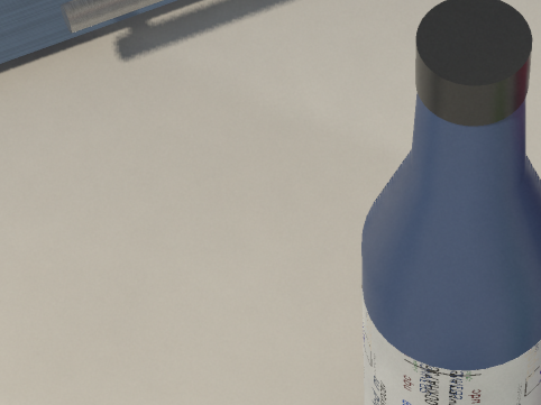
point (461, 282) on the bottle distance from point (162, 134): 9.9 inches
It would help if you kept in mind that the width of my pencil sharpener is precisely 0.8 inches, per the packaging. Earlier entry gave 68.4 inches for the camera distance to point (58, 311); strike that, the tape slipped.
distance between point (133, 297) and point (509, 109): 10.3 inches
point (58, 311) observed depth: 32.1 inches
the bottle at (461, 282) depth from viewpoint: 24.9 inches
